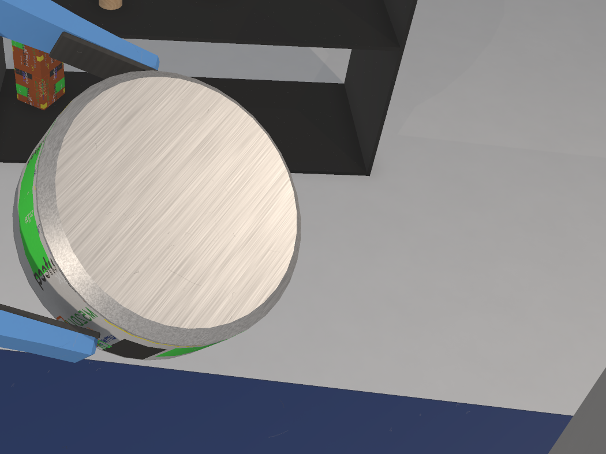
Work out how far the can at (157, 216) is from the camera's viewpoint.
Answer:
about 23.7 cm
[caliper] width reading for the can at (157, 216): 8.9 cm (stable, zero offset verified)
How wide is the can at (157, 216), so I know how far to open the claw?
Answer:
8.9 cm
